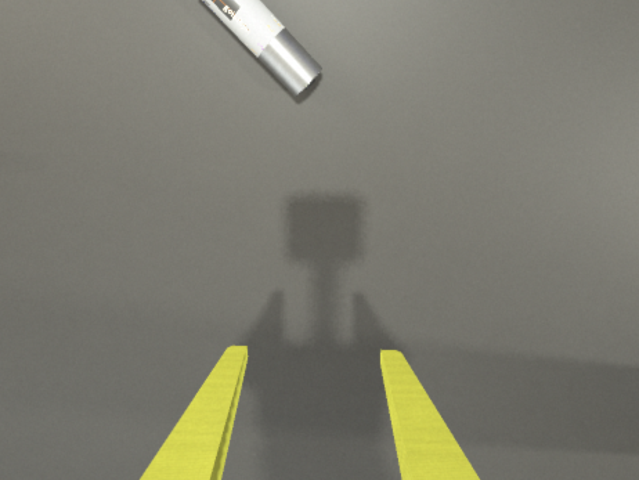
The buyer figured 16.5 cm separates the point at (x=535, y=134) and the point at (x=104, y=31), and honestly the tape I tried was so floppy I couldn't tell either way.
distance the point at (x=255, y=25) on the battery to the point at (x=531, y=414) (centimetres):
29.8
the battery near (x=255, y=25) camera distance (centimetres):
16.5
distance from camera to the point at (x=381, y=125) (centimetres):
20.1
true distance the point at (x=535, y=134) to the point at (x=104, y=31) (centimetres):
22.2
